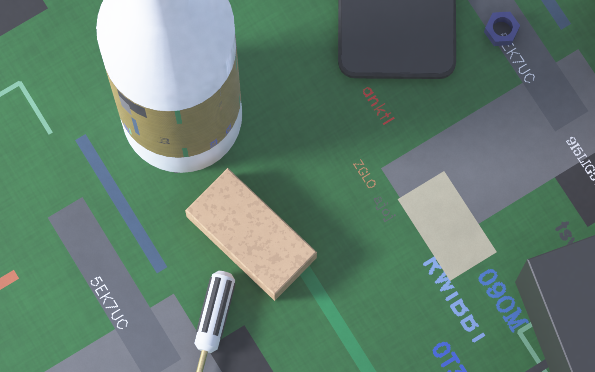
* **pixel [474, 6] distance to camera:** 1.43 meters
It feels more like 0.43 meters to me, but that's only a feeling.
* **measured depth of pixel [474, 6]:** 1.43 meters
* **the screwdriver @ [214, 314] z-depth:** 1.37 meters
